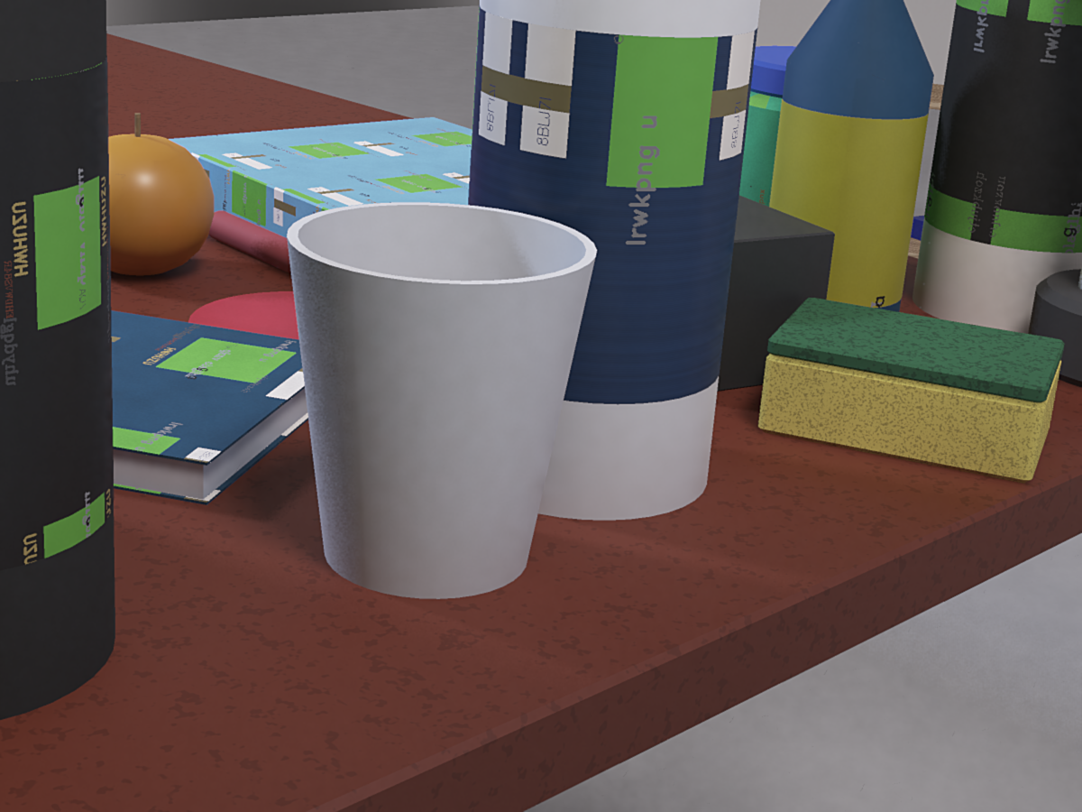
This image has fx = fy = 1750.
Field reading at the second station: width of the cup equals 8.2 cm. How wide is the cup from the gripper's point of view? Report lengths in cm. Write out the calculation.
Actual span = 8.2 cm (given)
There's nothing to calculate: the width is 8.2 cm.
